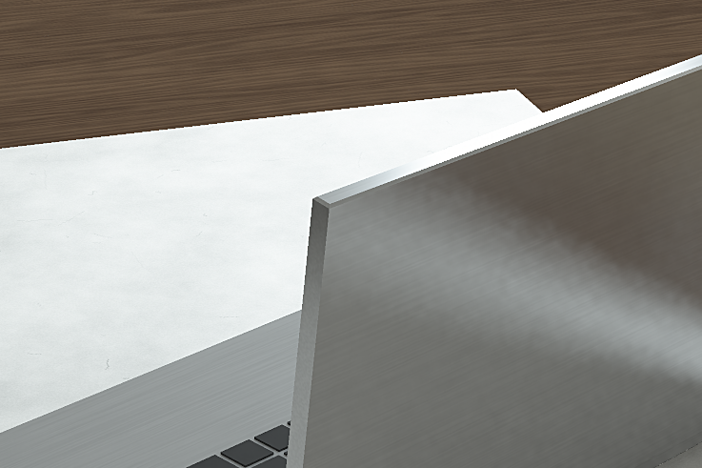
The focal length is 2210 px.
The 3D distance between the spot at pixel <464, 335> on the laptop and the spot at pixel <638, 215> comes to 95 mm.
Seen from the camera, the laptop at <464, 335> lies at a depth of 798 mm.
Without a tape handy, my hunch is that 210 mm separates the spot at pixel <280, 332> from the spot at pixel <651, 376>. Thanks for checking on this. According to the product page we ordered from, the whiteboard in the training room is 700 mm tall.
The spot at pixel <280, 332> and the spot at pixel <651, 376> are 206 mm apart.
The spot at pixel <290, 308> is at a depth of 1093 mm.
